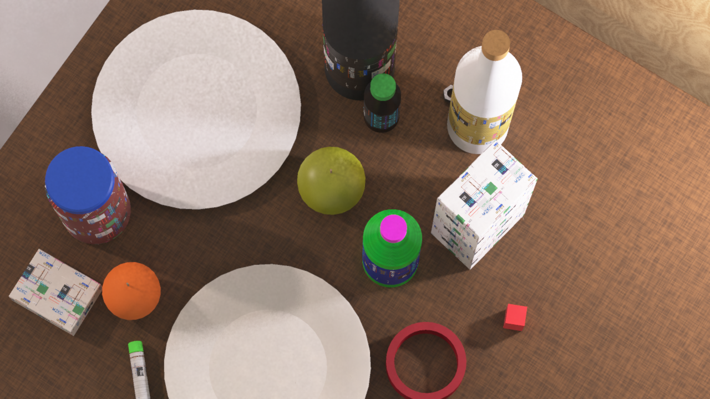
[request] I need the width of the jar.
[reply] The width of the jar is 0.08 meters.
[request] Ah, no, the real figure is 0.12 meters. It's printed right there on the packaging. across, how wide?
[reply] The span of the jar from edge to edge is 0.12 meters.
